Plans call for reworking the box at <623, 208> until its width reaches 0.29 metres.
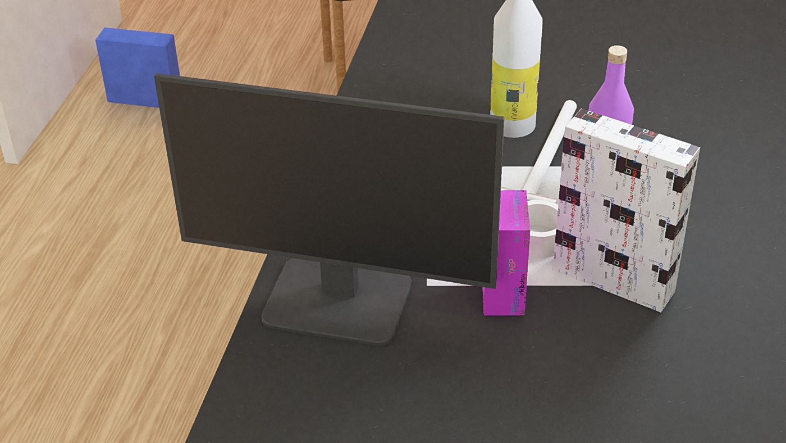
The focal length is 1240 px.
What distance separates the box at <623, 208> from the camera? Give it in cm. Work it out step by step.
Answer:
Real size ≈ 20.4 cm
Endpoints: (558, 199), (686, 221)
Size in pixels = √((686 - 558)² + (221 - 199)²) = 130 px
Depth = focal length × real size / size in pixels = 1240 × 20.4 / 130 = 194.6 cm
